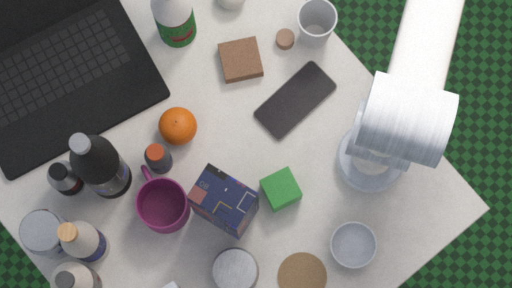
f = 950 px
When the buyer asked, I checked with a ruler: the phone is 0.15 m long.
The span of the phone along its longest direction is 0.15 m.
